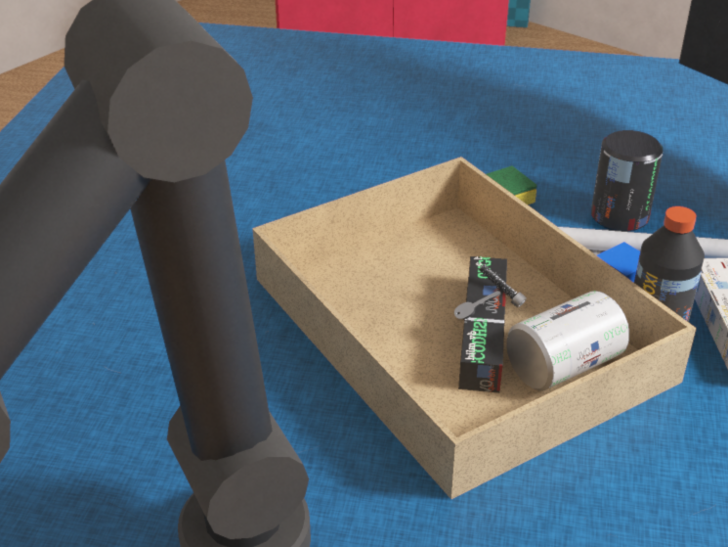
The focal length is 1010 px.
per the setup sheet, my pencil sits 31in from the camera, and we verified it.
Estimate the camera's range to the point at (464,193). around 51.5in
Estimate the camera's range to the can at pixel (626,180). around 48.9in
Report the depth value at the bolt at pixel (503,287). around 44in
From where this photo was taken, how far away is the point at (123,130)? around 22.6in
